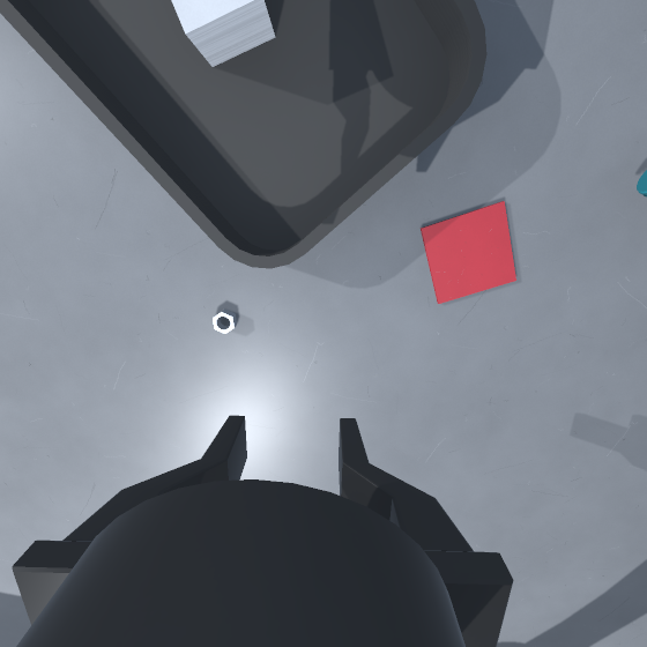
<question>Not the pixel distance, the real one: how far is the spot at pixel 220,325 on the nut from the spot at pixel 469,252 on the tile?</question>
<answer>0.159 m</answer>
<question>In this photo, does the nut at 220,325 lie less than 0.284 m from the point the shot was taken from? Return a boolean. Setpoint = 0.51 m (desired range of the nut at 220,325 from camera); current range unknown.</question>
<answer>True</answer>
